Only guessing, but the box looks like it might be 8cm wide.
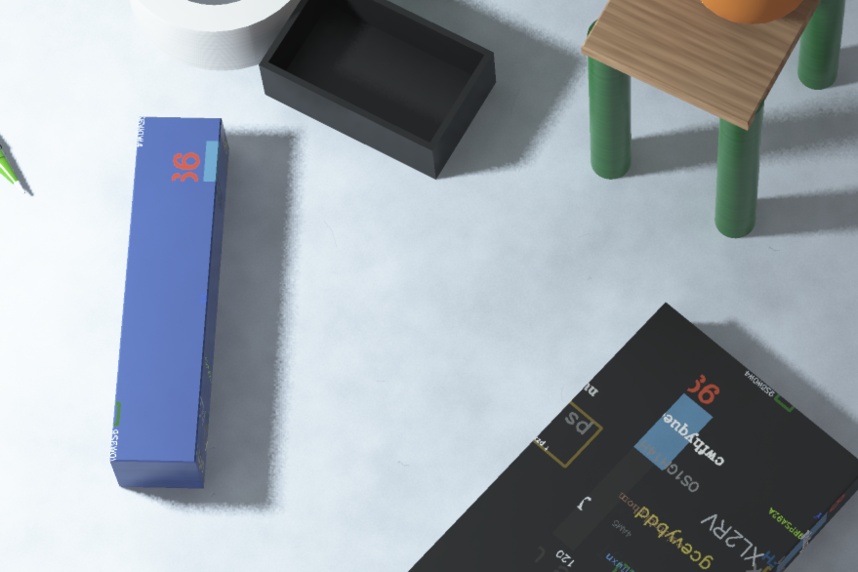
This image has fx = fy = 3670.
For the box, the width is 5cm.
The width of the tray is 8cm.
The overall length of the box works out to 20cm.
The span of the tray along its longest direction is 11cm.
